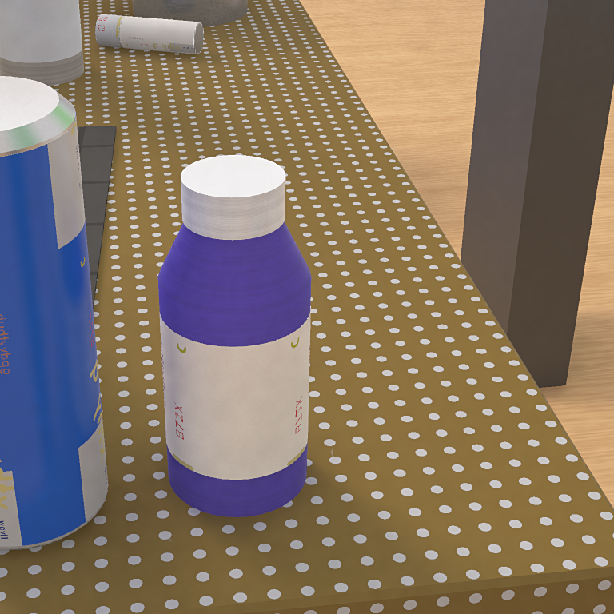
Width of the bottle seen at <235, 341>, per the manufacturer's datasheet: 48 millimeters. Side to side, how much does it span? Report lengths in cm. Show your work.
Physical span = 4.8 cm (as stated)
So the width is 4.8 cm.
